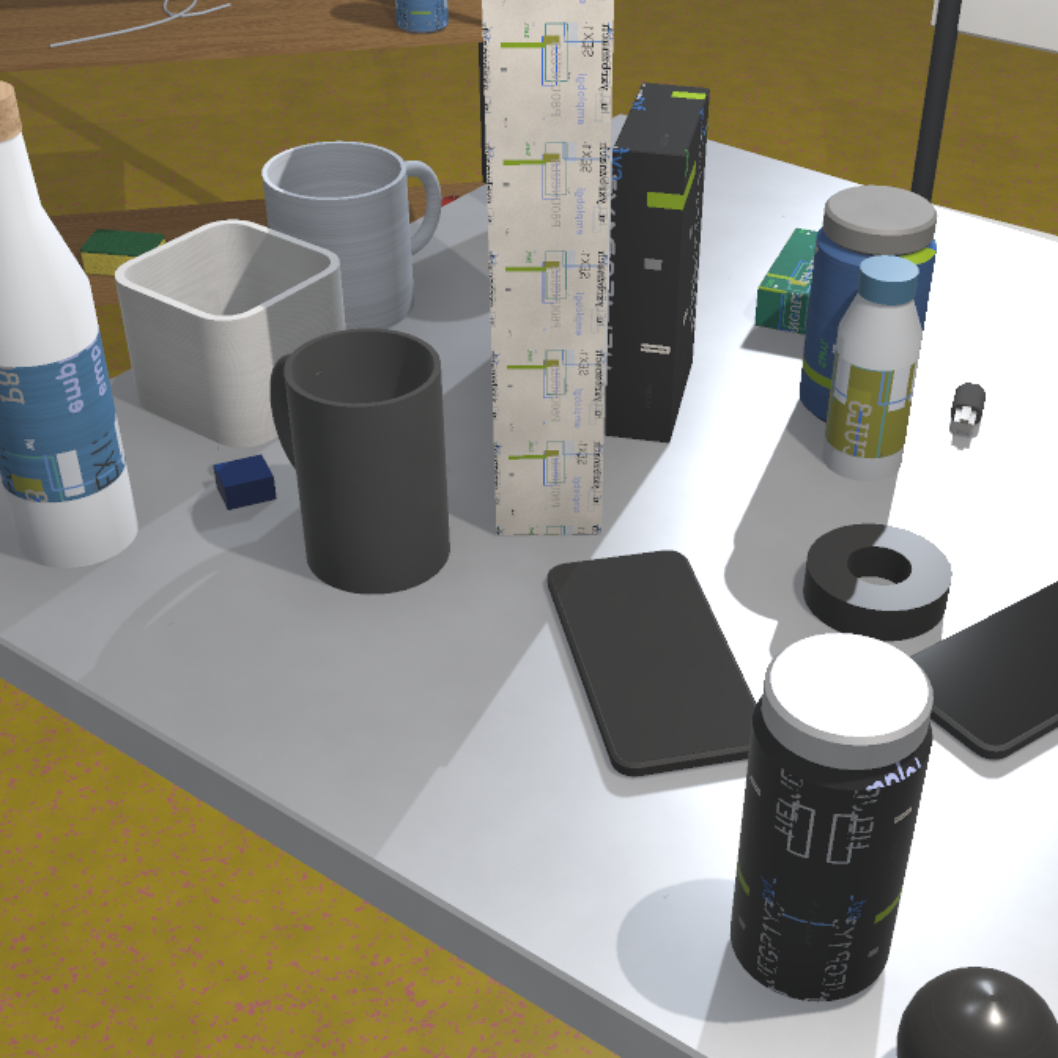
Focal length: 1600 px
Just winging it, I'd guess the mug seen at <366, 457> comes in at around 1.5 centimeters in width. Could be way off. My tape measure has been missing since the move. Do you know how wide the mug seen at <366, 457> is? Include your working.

Depth ≈ 76.7 cm
Edge pixels: (293, 465), (444, 457)
Span in the image = sqrt((444 - 293)^2 + (465 - 457)^2) = 151 px
Actual span = depth * span in the image / focal length = 76.7 * 151 / 1600 = 7.2 cm
